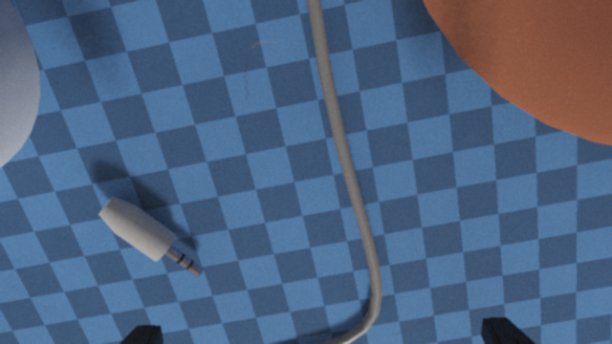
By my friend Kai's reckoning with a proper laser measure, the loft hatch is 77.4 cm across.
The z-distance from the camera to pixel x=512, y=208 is 16.9 cm.
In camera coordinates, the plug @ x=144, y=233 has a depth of 16.1 cm.
